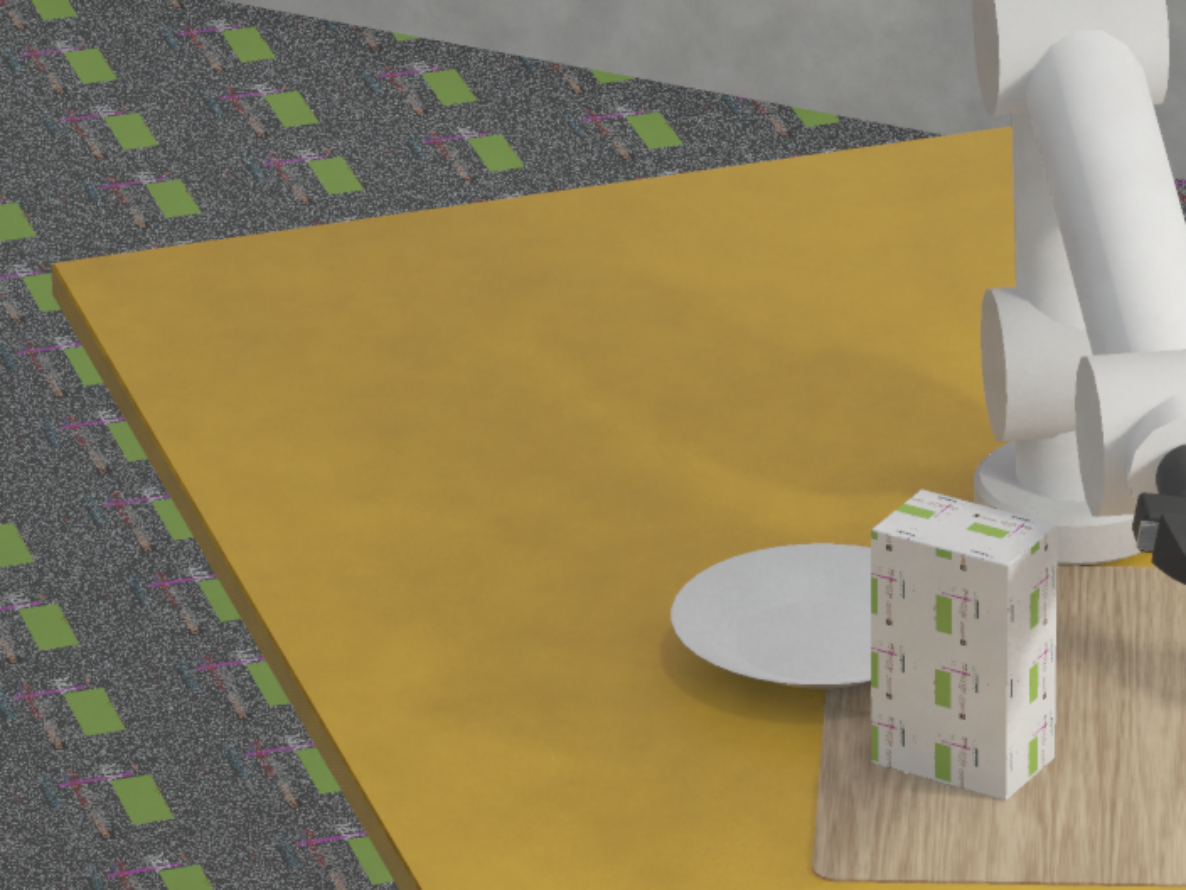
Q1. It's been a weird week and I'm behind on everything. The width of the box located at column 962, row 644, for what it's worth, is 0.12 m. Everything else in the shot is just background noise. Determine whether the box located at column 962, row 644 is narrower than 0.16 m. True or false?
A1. True

